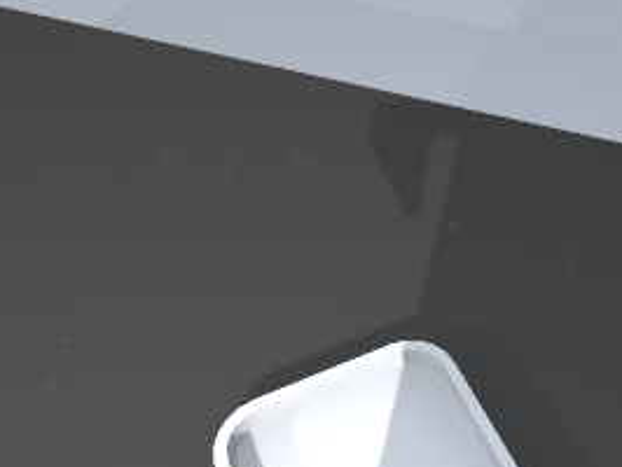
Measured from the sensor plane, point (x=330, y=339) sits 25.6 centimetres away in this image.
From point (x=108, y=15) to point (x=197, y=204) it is 179.8 centimetres.
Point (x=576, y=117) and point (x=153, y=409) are 138.8 centimetres apart.
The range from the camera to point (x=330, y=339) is 25.6 centimetres.
